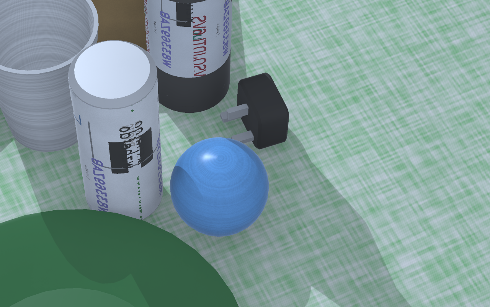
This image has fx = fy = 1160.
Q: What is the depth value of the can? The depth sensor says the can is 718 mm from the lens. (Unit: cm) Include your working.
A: Depth = 71.8 cm, as given
No estimate is needed, so the answer is 71.8 cm.
